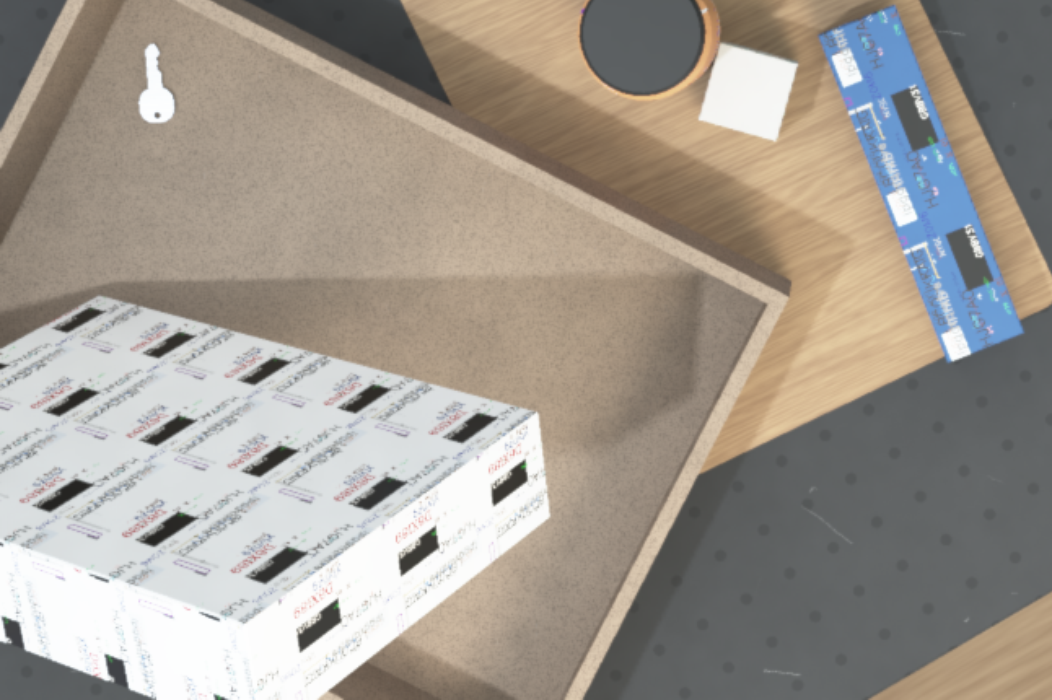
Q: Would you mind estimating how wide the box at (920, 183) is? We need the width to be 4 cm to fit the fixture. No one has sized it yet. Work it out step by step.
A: Distance ≈ 134.3 cm
Endpoints: (884, 198), (958, 168)
Size in the image = √((958 - 884)² + (198 - 168)²) = 80 px
Focal length ≈ 2540 px
Actual size = distance · size in the image / focal length = 134.3 · 80 / 2540 = 4.2 cm
